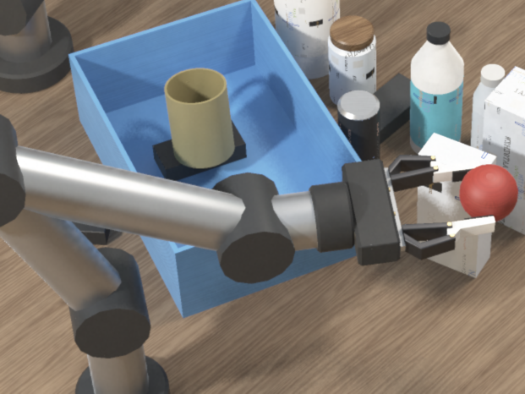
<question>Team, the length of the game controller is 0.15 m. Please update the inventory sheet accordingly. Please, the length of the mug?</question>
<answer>~0.13 m.</answer>
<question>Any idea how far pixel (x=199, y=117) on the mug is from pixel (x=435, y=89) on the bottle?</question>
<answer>~0.3 m.</answer>
